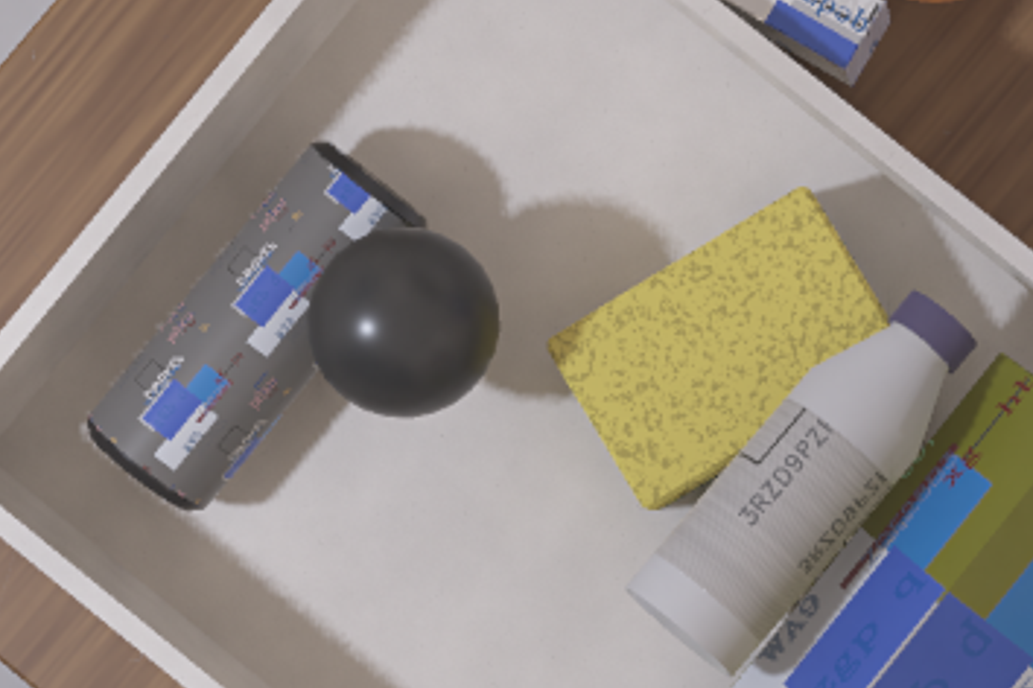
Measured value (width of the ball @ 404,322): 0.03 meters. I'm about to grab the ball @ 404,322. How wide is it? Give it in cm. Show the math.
Real size = 3.0 cm (as stated)
No estimate is needed, so the answer is 3.0 cm.
